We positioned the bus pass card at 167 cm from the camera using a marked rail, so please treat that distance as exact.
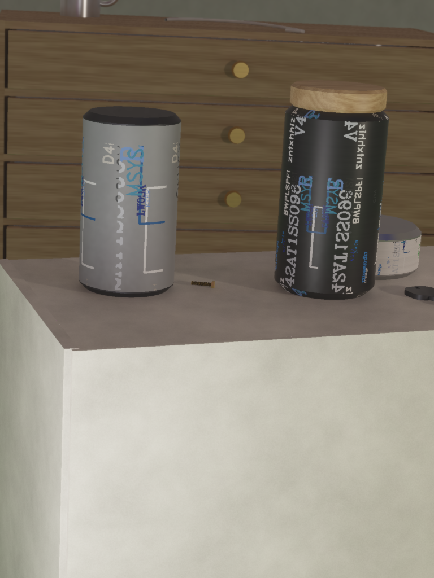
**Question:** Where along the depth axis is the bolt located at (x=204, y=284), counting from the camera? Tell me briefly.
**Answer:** About 90 cm.

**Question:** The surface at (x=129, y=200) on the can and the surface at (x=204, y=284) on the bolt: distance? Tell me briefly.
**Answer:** About 9 cm apart.

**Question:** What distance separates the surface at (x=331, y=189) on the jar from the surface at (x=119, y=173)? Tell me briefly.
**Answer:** Roughly 14 cm in a straight line.

